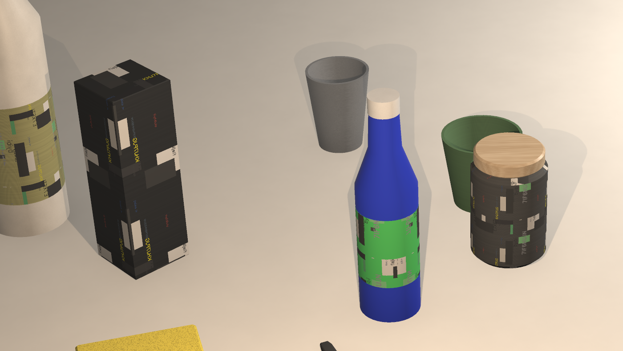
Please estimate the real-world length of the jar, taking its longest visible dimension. Probably 0.4 feet.
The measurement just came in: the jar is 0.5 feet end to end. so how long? 0.5 feet.
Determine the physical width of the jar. 0.3 feet
